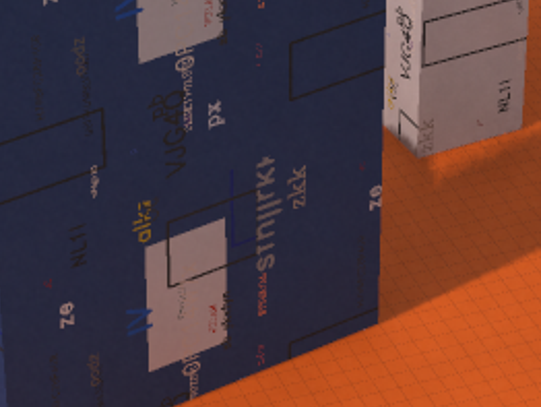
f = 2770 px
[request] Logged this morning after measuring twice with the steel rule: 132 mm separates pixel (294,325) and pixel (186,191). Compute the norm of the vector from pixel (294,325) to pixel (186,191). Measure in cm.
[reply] 13.2 centimeters.
